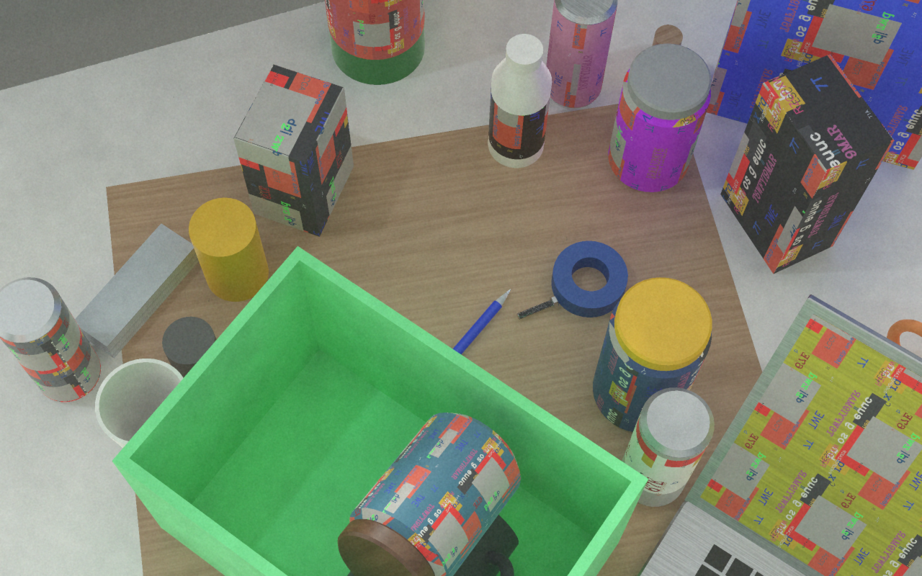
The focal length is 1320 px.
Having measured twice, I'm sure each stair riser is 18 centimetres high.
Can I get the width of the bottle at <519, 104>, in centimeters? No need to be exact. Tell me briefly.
Edge to edge, the bottle at <519, 104> spans 5 centimetres.
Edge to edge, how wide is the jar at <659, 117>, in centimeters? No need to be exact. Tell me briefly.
Width-wise, the jar at <659, 117> comes in at 7 centimetres.
